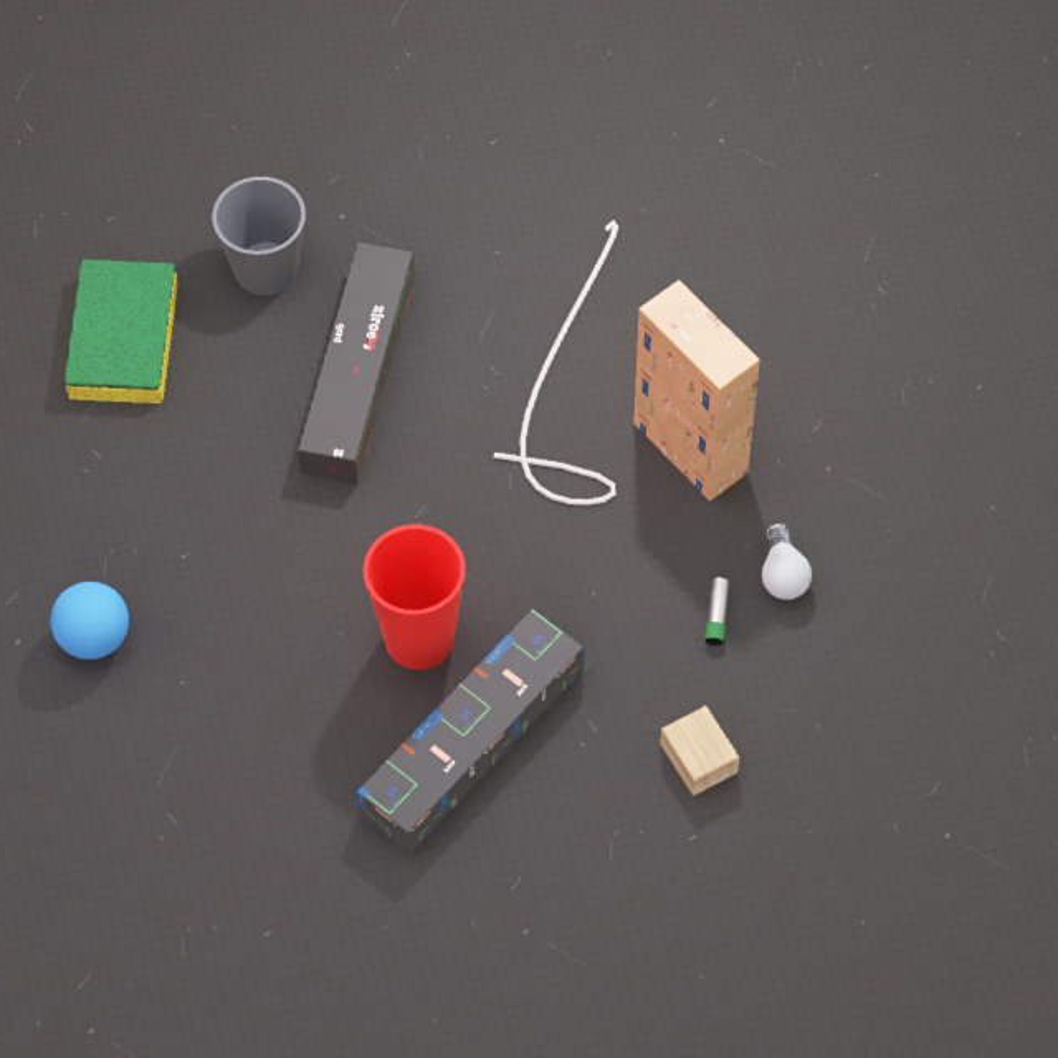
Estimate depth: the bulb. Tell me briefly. Looks like 2.49 meters.
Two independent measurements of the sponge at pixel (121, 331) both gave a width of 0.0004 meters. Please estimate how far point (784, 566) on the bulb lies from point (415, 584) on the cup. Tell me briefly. 0.27 meters or so.
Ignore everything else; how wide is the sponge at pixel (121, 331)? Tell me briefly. I think there's been a mix-up: it looks like 0.08 meters, not 0.0004 meters.
